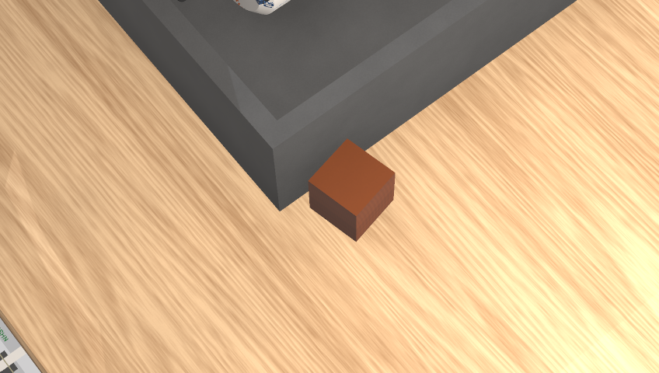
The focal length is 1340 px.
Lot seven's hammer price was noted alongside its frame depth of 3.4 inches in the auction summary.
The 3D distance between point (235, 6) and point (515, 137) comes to 7.4 inches.
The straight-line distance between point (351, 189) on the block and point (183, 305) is 4.4 inches.
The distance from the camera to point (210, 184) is 30 inches.
